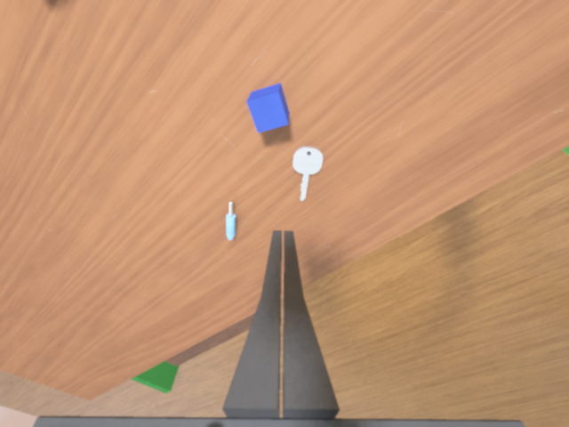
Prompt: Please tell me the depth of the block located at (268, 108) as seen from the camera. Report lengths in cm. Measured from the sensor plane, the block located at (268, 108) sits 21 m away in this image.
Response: It looks closer to 20.6 cm, so I'd double-check that 21 m.

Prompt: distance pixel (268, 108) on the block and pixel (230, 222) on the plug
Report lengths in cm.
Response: 12.8 cm.

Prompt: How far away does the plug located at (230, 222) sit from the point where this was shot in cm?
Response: 29.2 cm.

